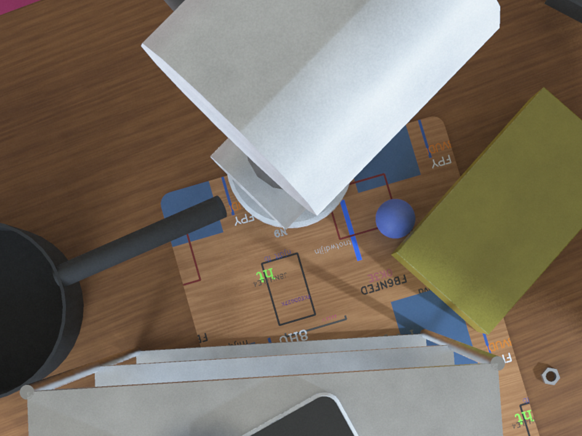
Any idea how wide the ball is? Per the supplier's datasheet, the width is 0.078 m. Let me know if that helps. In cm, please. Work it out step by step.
Actual size = 7.8 cm, as given
So the width is 7.8 cm.
